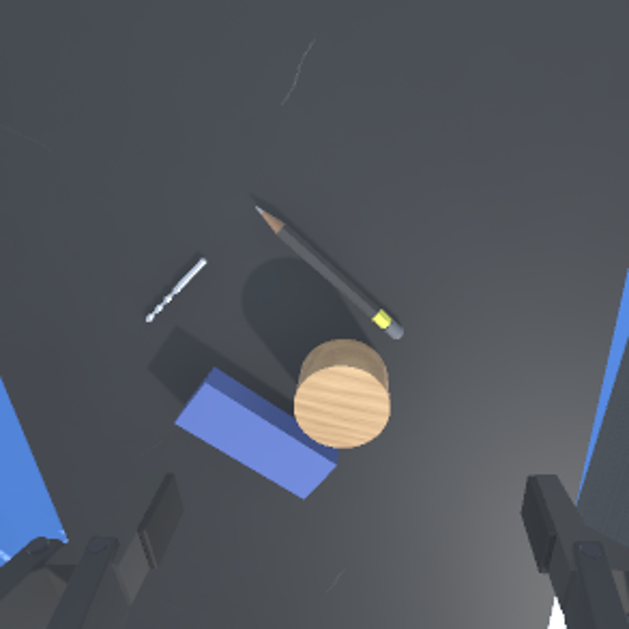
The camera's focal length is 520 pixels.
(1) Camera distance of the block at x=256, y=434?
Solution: approx. 0.292 meters
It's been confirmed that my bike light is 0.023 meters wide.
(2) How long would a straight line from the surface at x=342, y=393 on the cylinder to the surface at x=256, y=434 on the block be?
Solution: approx. 0.063 meters
